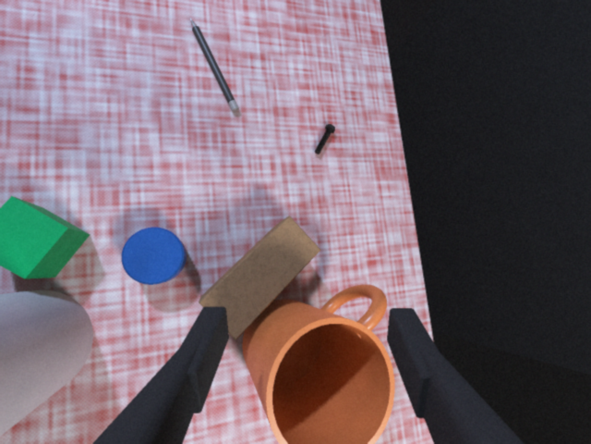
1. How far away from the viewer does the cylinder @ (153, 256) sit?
21.2 cm
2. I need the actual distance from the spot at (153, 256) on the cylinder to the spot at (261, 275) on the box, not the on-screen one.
7.9 cm
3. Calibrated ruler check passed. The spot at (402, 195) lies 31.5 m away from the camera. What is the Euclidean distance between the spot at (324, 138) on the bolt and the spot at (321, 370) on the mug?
21.1 cm
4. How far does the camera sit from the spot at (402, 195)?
31.5 m can't be right. It looks like about 31.5 cm.
